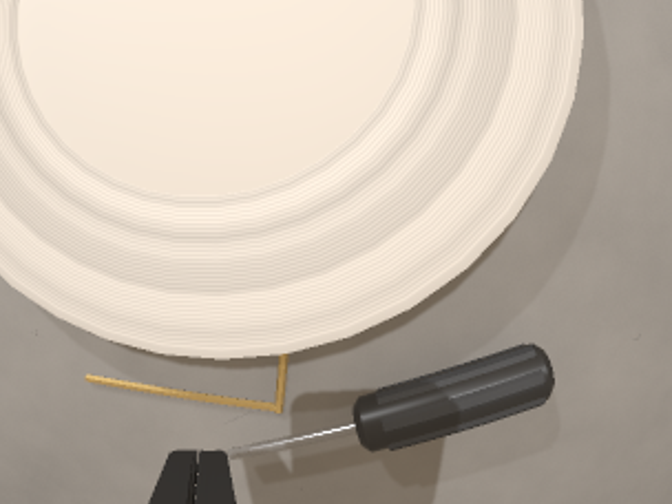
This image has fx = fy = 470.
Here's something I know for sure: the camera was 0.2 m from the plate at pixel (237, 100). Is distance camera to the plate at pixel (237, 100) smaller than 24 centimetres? yes
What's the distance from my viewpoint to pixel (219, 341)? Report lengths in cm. 20.6 centimetres.
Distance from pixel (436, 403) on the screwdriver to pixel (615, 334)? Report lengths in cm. I get 11.9 centimetres.
